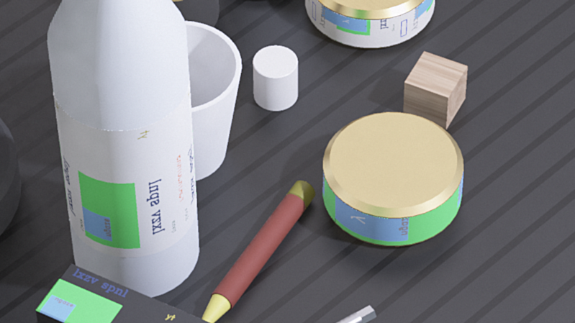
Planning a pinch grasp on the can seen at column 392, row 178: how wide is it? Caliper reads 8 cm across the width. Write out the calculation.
Actual size = 8.0 cm (from the question)
No estimate is needed, so the answer is 8.0 cm.
